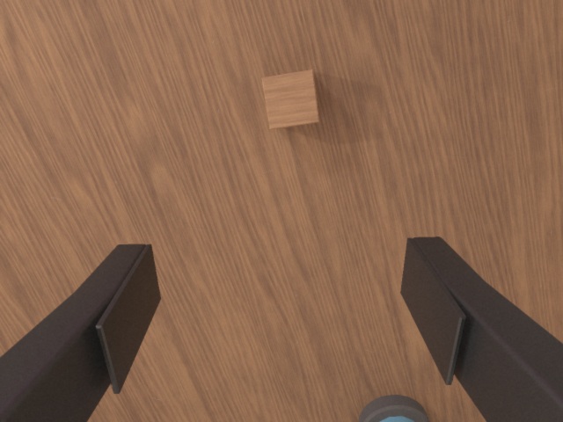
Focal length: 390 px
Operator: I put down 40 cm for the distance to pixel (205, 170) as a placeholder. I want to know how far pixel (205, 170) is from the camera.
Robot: 41.4 cm
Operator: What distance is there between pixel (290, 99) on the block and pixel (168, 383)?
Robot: 39.3 cm
